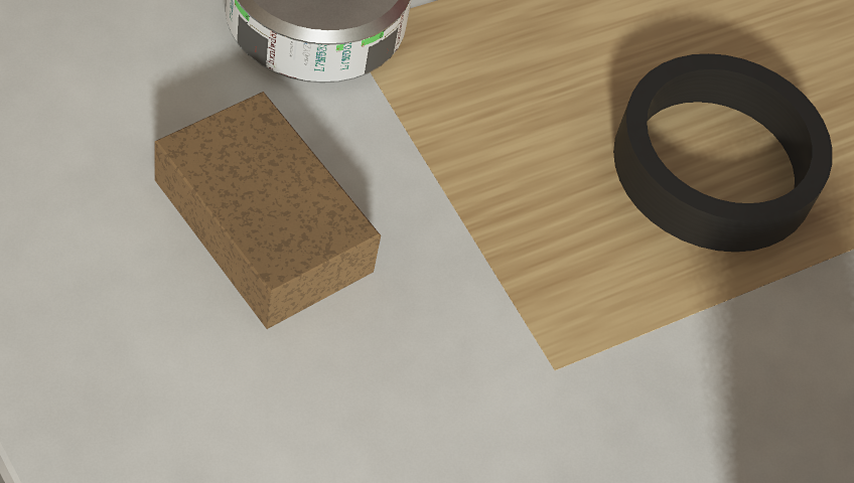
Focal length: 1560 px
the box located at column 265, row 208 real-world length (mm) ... 92
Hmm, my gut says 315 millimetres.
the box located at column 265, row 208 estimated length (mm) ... 92
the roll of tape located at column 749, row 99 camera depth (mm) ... 729
